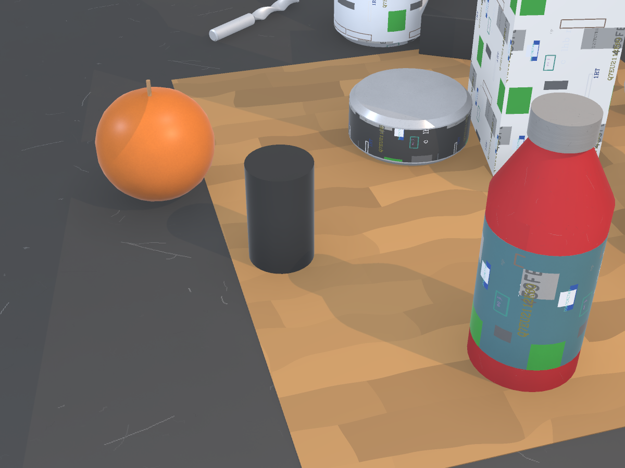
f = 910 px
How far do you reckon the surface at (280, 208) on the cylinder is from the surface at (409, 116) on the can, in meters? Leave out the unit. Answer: 0.147
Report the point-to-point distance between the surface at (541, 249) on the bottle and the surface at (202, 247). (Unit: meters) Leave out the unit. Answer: 0.222
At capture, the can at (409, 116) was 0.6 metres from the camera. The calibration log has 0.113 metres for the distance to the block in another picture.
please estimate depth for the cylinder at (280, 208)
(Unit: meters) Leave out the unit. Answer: 0.495
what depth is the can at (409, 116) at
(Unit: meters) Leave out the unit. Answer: 0.6
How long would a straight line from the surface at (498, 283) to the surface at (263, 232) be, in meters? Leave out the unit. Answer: 0.145
